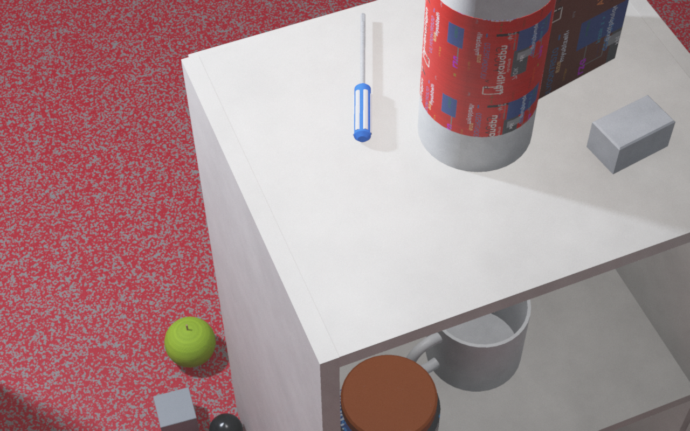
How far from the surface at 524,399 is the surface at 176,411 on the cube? about 18.3 inches
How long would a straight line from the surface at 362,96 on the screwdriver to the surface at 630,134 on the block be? about 8 inches
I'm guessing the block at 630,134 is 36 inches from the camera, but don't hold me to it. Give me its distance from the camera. about 35.2 inches
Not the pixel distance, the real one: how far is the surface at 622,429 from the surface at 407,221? about 21.8 inches
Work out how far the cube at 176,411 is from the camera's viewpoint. about 55.6 inches
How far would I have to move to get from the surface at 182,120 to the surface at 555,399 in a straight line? about 31.8 inches
